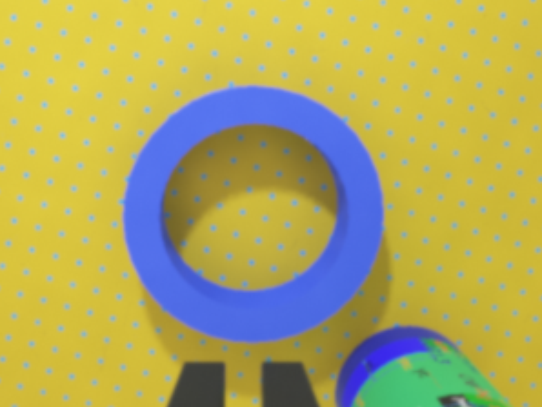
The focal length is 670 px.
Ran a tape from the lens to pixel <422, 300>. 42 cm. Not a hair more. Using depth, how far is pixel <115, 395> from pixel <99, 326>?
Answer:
4.5 cm
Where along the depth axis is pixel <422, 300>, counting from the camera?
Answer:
42 cm
